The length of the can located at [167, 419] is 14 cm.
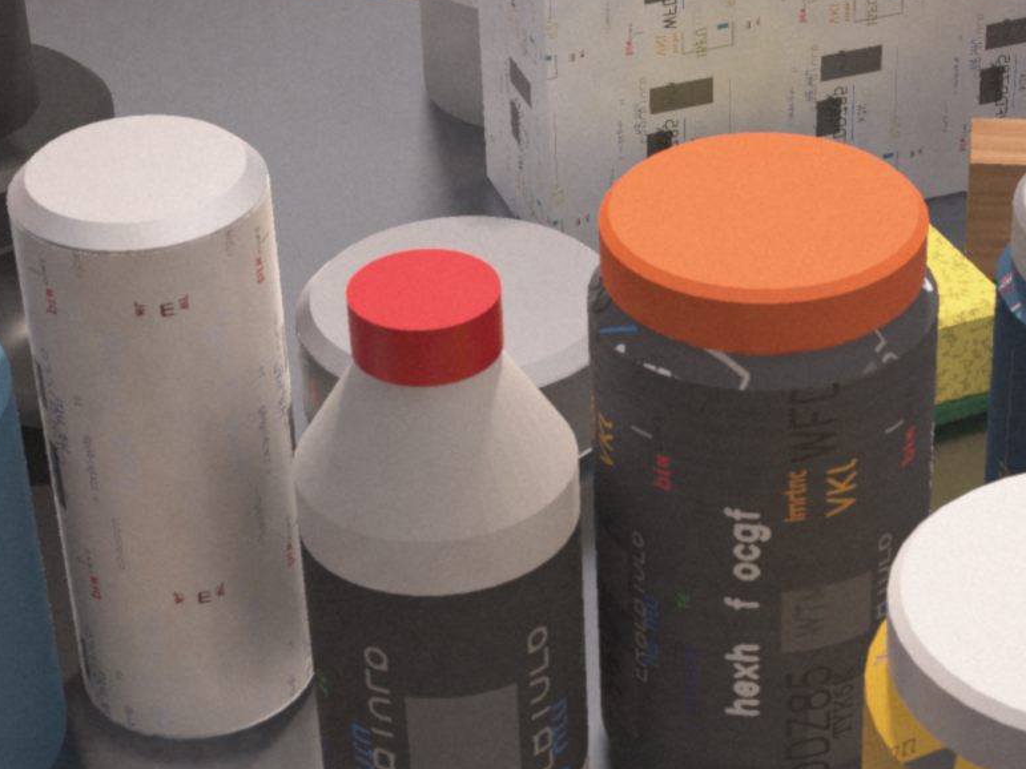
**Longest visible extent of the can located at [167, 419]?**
14 cm

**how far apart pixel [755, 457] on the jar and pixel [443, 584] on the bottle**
6.6 cm

